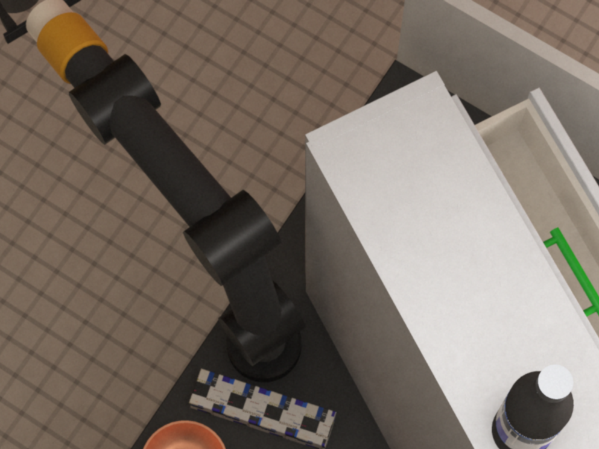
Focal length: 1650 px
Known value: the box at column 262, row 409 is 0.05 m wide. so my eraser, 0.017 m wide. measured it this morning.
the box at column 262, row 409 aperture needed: 0.05 m
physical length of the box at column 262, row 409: 0.18 m
